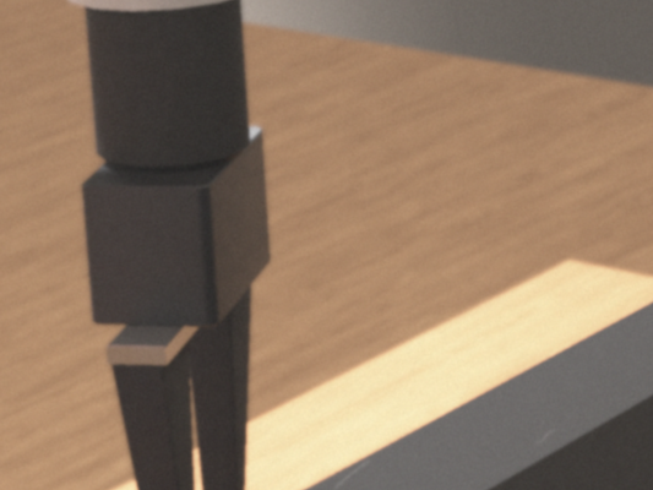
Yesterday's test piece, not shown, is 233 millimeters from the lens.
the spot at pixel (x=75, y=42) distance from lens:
6323 millimeters.
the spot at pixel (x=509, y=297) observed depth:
2268 millimeters.
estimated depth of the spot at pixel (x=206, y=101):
964 millimeters.
